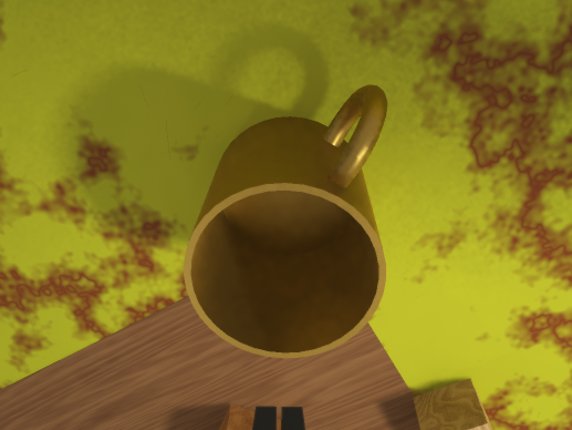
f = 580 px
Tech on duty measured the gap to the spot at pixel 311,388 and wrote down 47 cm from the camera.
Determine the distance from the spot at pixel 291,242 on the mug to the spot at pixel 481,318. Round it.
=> 16 cm
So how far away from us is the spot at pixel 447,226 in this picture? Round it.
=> 41 cm
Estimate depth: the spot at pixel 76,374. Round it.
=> 47 cm
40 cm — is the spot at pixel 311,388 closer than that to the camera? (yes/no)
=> No
